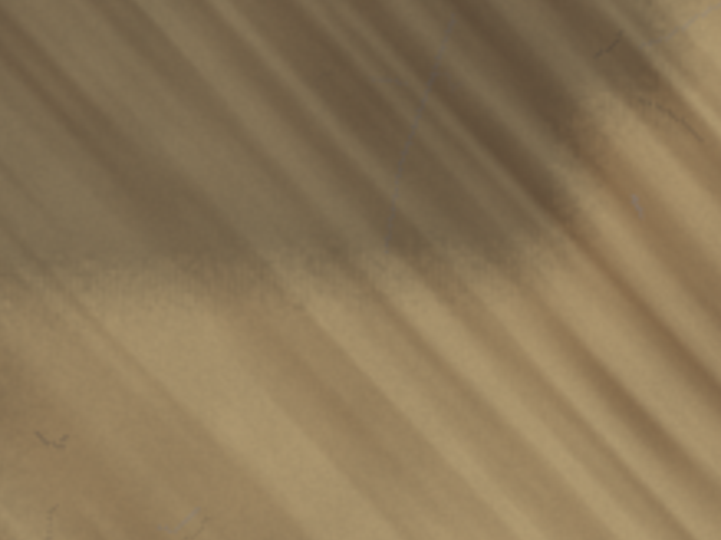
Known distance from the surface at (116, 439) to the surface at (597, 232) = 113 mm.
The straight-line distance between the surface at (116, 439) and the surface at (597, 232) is 113 mm.
